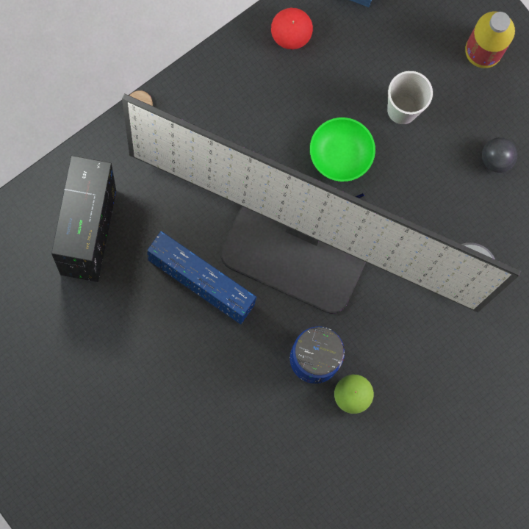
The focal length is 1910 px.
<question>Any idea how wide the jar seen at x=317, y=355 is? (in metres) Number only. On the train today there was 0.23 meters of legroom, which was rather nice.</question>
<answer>0.08</answer>
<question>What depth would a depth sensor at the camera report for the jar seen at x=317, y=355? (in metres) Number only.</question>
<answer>2.93</answer>
